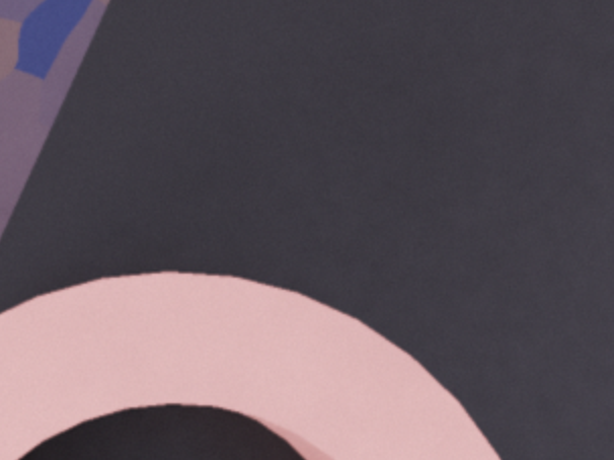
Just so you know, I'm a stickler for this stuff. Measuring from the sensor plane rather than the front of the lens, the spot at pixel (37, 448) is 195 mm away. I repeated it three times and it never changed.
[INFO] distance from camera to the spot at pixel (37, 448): 195 mm
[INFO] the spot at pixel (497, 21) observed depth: 223 mm
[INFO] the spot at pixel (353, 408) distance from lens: 158 mm
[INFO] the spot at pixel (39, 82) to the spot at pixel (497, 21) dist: 96 mm
